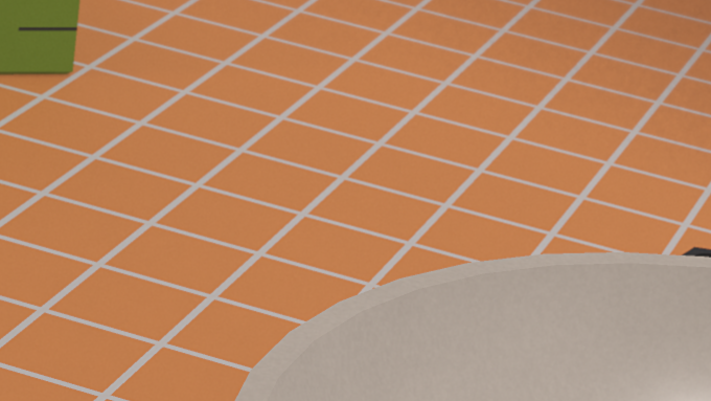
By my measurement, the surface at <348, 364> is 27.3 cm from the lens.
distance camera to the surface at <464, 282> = 28.8 cm
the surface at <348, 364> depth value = 27.3 cm
